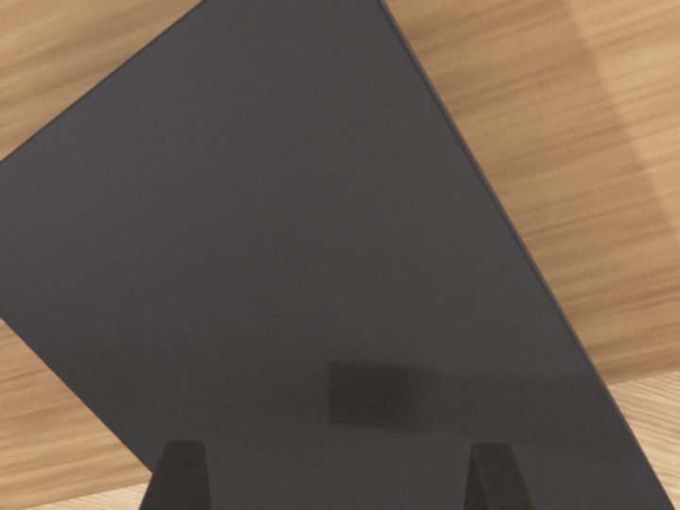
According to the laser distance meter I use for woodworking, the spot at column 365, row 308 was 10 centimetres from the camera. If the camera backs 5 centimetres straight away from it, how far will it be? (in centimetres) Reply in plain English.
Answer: Going by the figure you gave, it's 15 centimetres.
